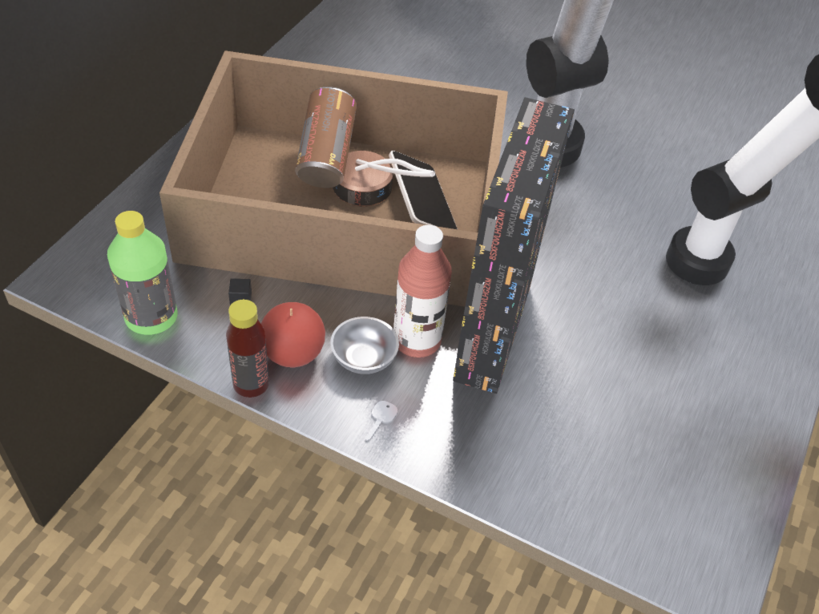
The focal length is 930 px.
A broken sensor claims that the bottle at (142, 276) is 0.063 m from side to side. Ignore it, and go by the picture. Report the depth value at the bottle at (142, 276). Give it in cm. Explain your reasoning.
Actual size ≈ 6.3 cm
Opposite edges: (114, 279), (168, 265)
Apparent size = √((168 − 114)² + (279 − 265)²) = 56 px
Depth = focal length × actual size ÷ apparent size = 930 × 6.3 ÷ 56 = 104.6 cm
